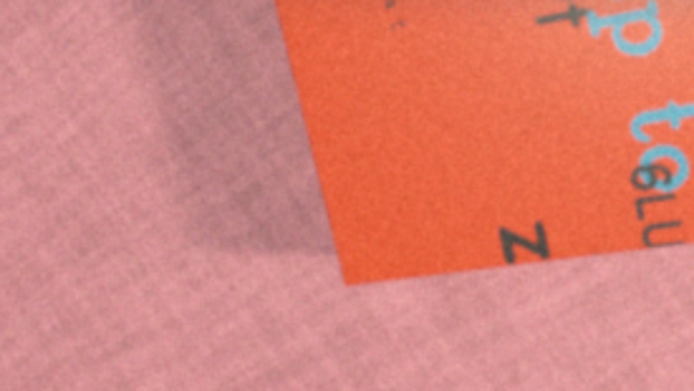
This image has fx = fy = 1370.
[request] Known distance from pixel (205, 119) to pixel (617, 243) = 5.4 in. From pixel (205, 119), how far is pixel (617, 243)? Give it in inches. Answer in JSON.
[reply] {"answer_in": 5.4}
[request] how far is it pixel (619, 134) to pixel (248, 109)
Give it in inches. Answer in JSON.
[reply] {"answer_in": 4.7}
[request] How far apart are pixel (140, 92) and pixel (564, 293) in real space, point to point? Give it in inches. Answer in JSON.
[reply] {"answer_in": 5.9}
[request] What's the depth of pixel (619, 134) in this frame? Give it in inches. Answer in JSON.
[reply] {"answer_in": 14.9}
